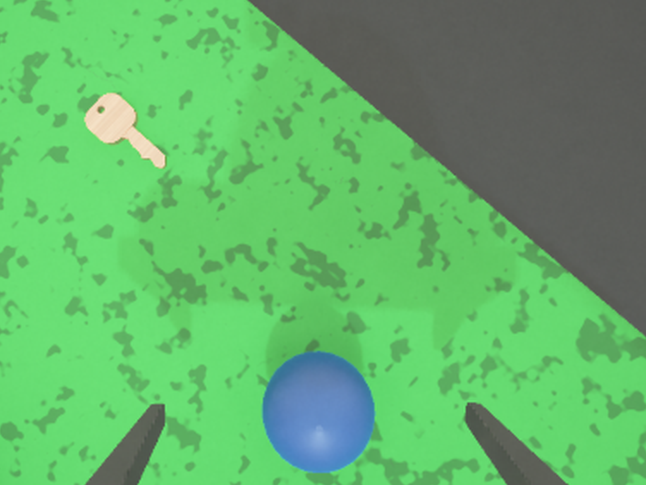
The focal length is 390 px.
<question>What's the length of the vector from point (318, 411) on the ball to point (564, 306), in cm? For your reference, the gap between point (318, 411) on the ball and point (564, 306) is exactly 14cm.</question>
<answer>It's 14cm.</answer>
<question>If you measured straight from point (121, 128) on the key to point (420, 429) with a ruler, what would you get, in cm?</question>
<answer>Straight line: 22.5cm.</answer>
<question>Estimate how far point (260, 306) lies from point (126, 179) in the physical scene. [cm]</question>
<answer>It comes to 10.3cm.</answer>
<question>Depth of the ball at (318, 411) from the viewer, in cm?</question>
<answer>It's 15cm away.</answer>
